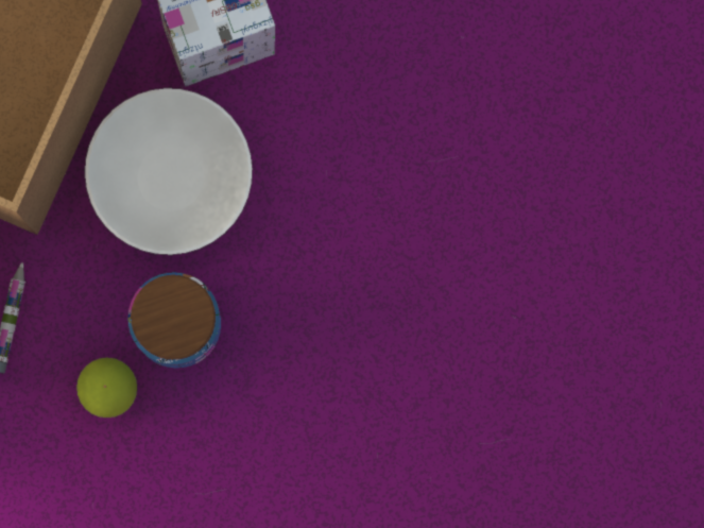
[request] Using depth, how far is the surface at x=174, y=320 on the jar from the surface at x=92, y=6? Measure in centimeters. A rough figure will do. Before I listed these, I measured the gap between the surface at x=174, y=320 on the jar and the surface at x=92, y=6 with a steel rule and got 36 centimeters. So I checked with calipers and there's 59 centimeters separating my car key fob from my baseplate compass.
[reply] 36 centimeters
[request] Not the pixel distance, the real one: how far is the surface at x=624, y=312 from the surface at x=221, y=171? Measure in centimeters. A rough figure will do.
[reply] 43 centimeters
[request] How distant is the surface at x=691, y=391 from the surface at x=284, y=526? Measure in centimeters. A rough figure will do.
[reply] 44 centimeters
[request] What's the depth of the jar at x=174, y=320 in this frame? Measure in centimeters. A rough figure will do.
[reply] 239 centimeters
